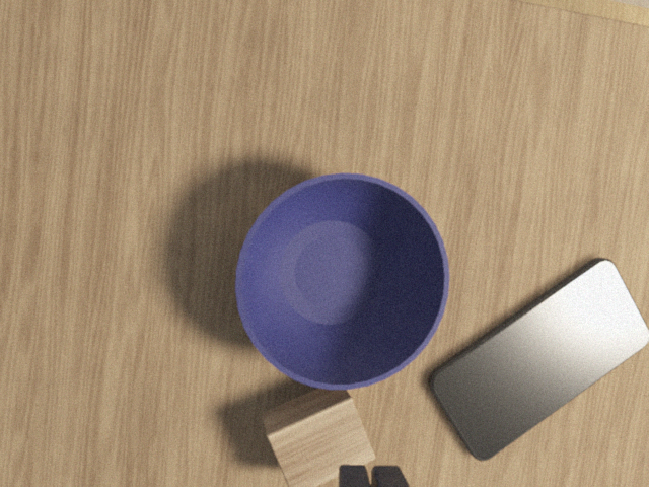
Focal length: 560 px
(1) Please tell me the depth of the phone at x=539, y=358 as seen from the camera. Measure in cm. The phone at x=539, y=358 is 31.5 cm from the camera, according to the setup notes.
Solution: 31.5
